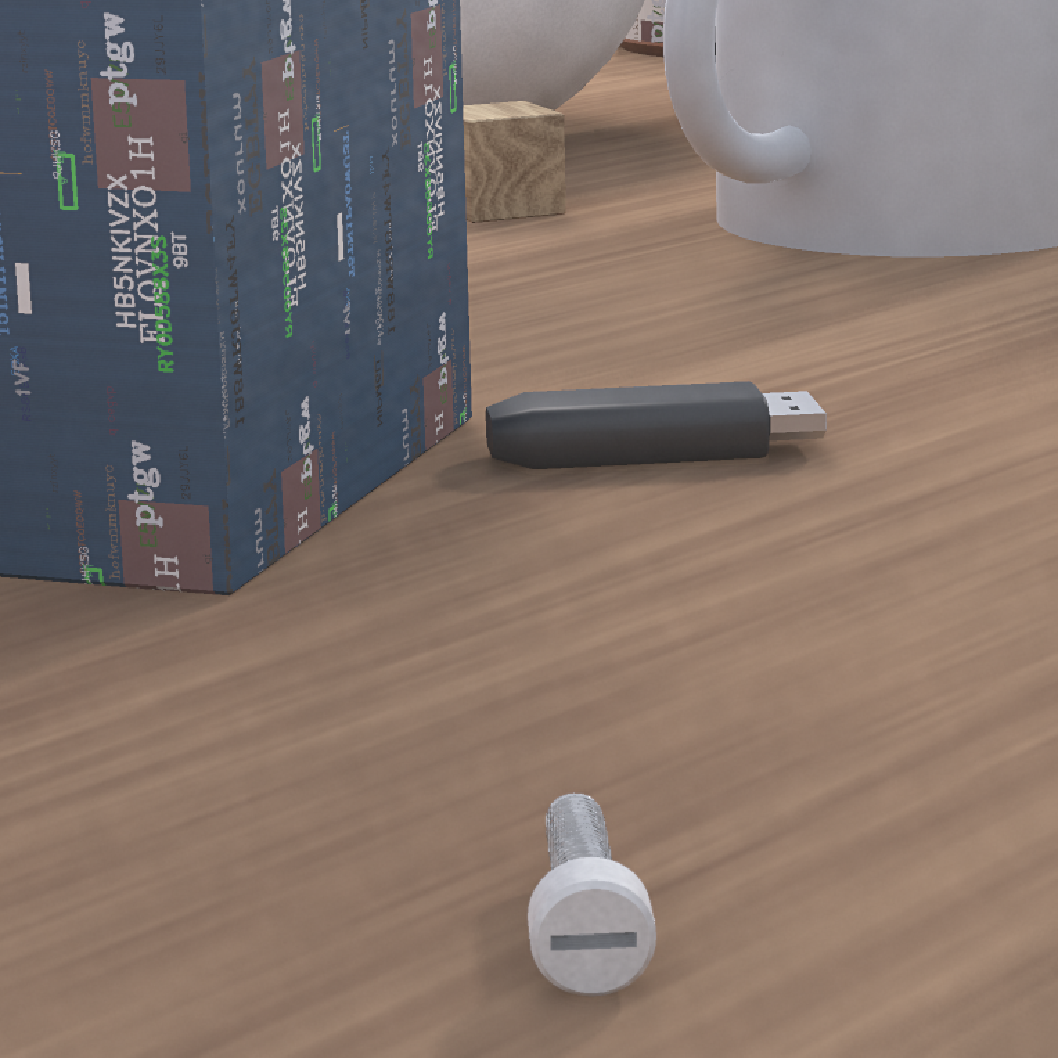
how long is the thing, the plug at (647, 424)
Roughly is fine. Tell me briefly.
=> The span of the plug at (647, 424) along its longest direction is 0.05 m.
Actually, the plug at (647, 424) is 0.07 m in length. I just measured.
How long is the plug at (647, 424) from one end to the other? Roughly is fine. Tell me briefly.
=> The span of the plug at (647, 424) along its longest direction is 0.07 m.
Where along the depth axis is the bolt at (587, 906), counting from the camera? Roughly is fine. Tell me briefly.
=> Seen from the camera, the bolt at (587, 906) lies at a depth of 0.35 m.
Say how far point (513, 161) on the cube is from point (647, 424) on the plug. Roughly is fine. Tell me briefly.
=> Straight-line distance, point (513, 161) on the cube to point (647, 424) on the plug: 0.28 m.
